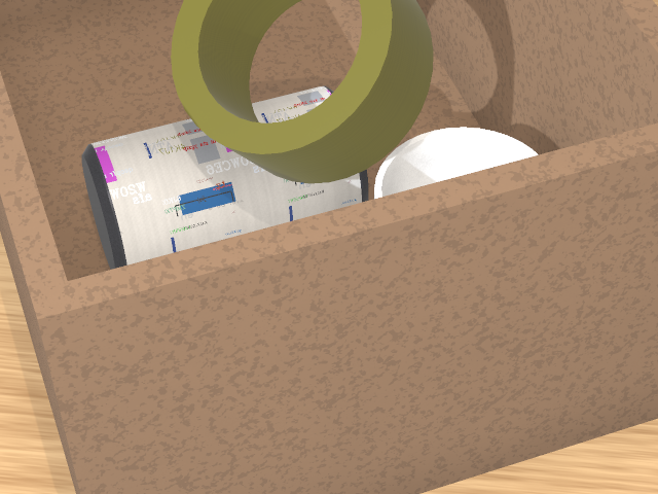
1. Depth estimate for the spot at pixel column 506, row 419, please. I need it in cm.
Approximately 63.8 cm.
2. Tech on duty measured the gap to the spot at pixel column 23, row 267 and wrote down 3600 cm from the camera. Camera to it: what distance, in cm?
3600 cm can't be right. It looks like about 51.8 cm.
